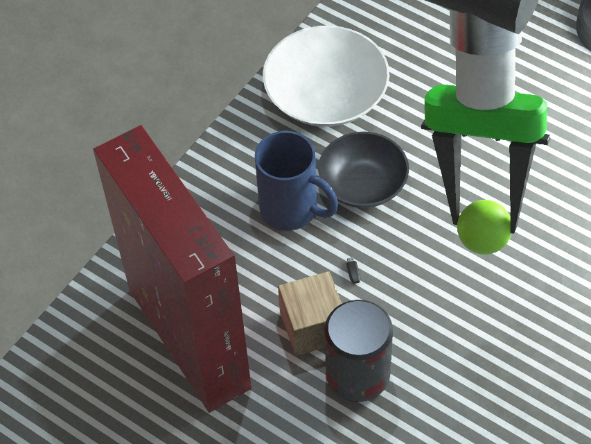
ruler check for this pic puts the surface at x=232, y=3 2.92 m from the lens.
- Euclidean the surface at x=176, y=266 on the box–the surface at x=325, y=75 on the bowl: 0.56 m
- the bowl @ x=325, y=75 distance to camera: 1.81 m
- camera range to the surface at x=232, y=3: 2.92 m
